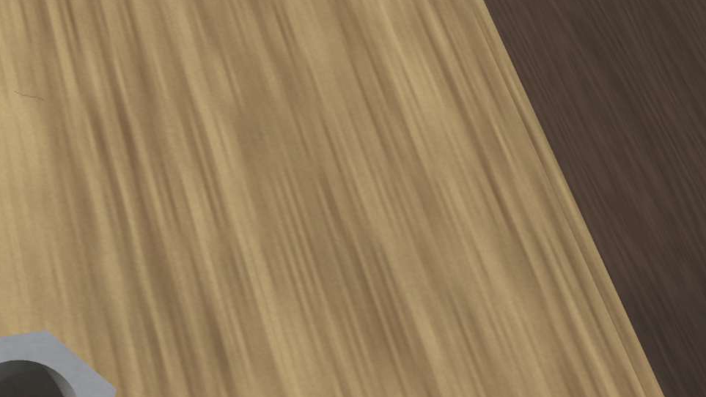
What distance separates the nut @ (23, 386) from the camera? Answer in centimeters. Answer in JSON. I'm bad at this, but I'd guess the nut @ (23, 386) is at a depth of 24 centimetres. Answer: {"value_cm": 25.7}
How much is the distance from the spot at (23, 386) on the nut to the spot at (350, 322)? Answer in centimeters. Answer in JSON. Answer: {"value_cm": 6.5}
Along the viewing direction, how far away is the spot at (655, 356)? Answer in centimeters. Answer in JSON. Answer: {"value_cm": 153.5}
